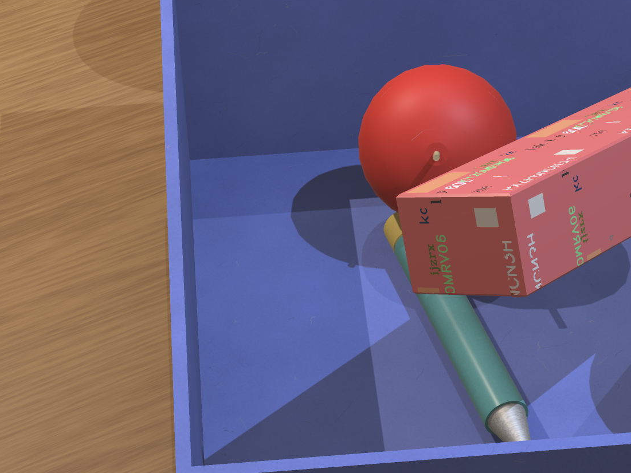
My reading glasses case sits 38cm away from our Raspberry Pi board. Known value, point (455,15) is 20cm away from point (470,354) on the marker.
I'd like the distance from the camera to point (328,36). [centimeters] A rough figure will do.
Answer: Around 106cm.
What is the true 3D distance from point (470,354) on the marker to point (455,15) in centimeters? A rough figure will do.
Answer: 20cm.
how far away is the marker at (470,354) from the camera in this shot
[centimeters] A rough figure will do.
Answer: Around 96cm.
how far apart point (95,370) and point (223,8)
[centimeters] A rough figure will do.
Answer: Around 20cm.
